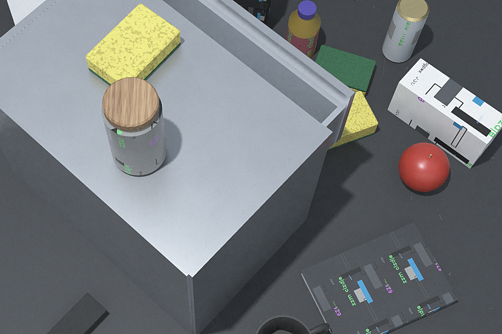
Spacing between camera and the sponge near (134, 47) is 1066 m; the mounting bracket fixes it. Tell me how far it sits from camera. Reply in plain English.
1066 m can't be right. It looks like about 1066 millimetres.
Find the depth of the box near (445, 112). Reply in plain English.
About 1311 millimetres.
